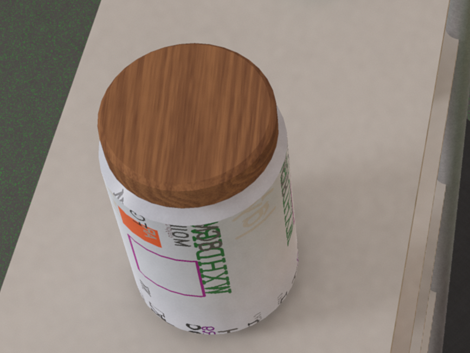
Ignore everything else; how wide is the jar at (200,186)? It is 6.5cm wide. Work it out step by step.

Real size ≈ 6.5 cm (given)
There's nothing to calculate: the width is 6.5 cm.
